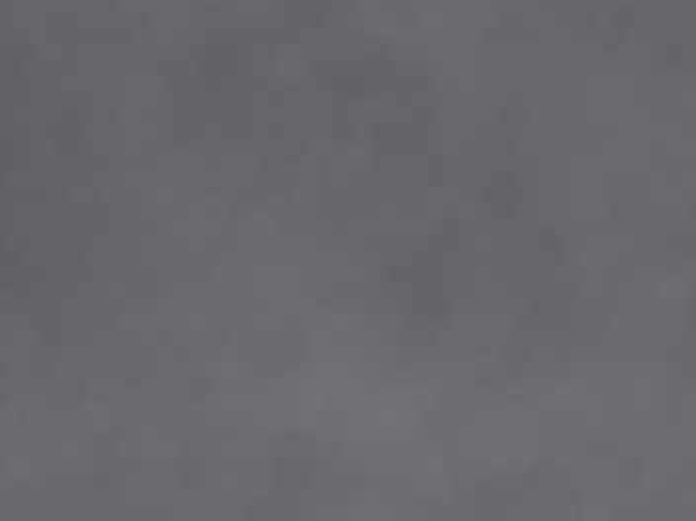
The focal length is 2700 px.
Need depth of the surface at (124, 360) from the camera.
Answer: 615 mm.
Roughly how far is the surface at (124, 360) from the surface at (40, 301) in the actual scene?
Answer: 24 mm.
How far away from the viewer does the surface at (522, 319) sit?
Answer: 630 mm.
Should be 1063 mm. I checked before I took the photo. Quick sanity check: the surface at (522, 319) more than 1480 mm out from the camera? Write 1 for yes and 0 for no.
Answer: 0
